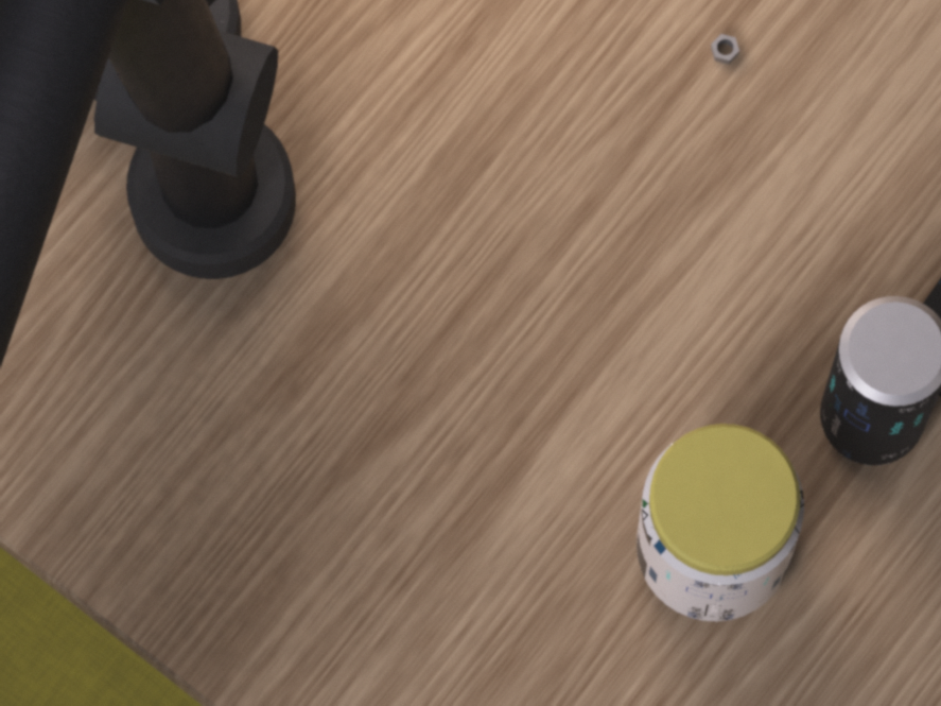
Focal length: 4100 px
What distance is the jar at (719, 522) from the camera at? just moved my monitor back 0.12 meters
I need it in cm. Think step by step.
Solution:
True size ≈ 7.4 cm
Opposite edges: (642, 503), (795, 541)
Size in pixels = √((795 - 642)² + (541 - 503)²) = 158 px
Distance from the camera = focal length · true size / size in pixels = 4100 · 7.4 / 158 = 192.0 cm
